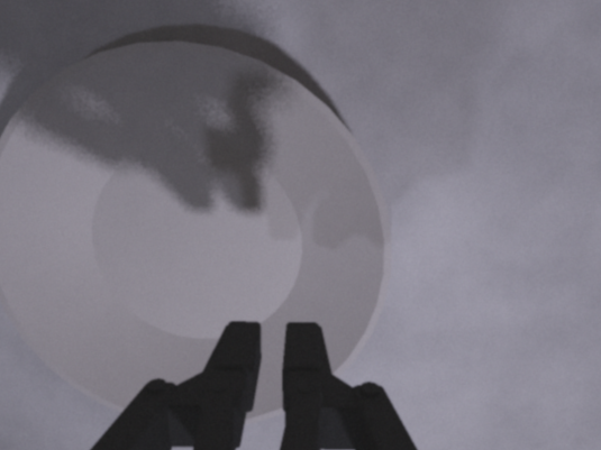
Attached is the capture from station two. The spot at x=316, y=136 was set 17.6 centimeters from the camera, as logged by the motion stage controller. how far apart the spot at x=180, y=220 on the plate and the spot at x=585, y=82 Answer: 17.6 centimeters.
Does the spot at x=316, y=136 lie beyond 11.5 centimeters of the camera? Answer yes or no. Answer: Yes.
